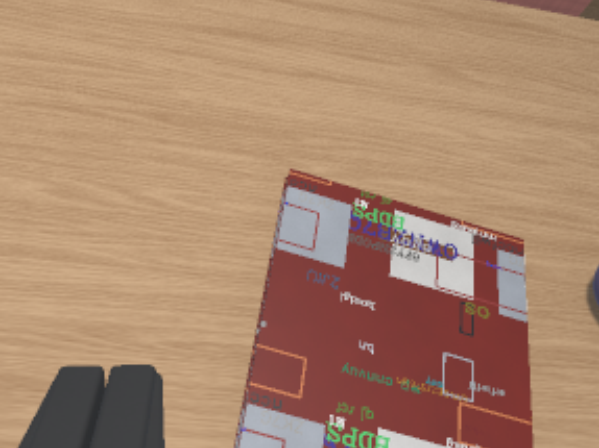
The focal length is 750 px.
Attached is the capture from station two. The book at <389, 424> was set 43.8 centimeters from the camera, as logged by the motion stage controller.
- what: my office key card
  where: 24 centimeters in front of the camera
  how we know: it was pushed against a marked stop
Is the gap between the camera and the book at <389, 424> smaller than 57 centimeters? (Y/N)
Y
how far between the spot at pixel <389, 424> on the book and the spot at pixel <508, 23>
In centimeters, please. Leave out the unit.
40.2
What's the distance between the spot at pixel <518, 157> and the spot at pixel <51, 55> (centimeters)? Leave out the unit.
35.9
